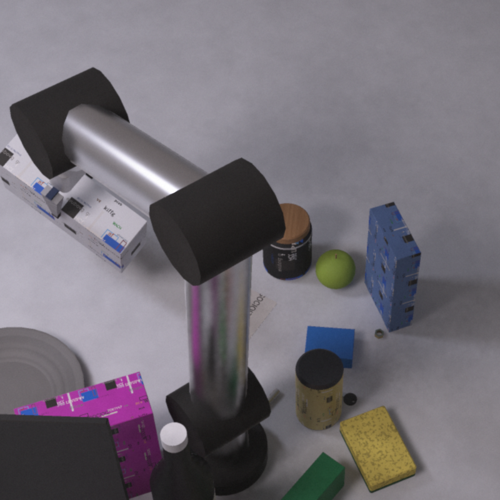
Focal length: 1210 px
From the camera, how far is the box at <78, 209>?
It's about 163 centimetres away.
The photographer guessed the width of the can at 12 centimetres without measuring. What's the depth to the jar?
182 centimetres or so.
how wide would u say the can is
Around 6 centimetres across.
